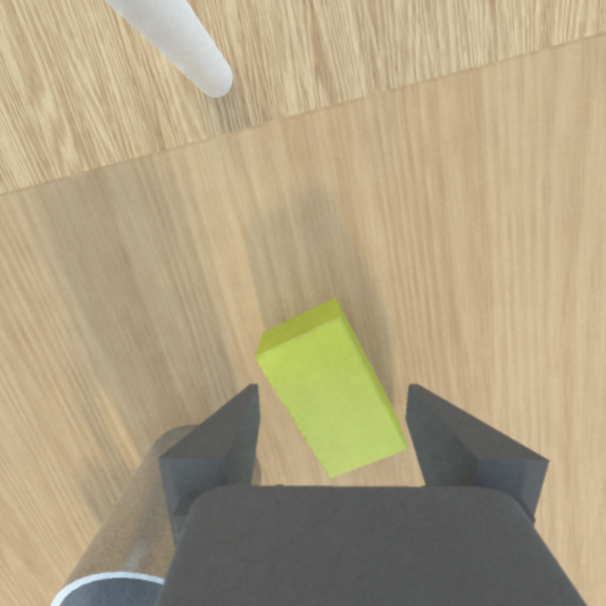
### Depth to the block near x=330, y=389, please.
6.3 inches.

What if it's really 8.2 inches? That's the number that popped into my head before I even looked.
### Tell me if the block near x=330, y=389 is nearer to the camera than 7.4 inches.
Yes.

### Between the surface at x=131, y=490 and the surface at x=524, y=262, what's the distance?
9.1 inches.

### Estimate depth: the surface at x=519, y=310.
7 inches.

